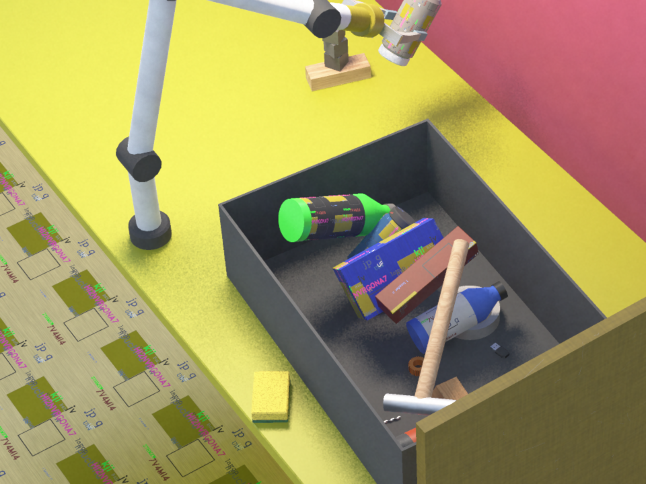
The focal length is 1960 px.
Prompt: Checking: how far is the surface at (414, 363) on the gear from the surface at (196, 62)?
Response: about 88 centimeters

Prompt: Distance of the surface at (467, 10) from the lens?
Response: about 369 centimeters

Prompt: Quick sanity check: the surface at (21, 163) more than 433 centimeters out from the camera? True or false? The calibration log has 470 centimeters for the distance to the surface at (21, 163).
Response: true

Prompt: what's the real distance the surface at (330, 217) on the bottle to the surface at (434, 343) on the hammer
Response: about 29 centimeters

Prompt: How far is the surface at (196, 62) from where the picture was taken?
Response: about 364 centimeters

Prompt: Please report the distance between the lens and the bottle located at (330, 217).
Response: about 307 centimeters

